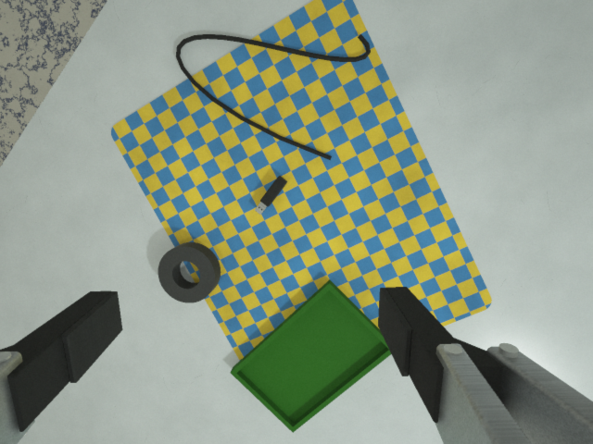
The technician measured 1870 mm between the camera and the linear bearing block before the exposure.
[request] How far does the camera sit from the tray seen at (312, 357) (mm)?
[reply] 398 mm.
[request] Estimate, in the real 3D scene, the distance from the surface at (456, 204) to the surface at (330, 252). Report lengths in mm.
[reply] 138 mm.
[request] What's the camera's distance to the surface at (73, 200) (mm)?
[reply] 402 mm.
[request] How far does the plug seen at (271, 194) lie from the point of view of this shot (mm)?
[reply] 362 mm.
